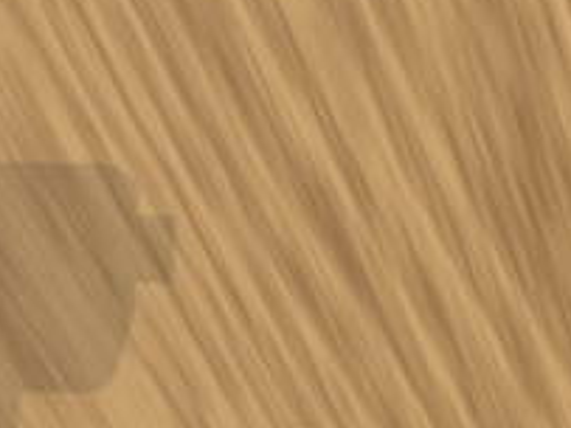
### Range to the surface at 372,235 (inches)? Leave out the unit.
13.8

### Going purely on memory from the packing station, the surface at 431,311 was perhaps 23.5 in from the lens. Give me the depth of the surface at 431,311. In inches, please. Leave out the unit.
14.4

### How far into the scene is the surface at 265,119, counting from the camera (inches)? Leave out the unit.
13

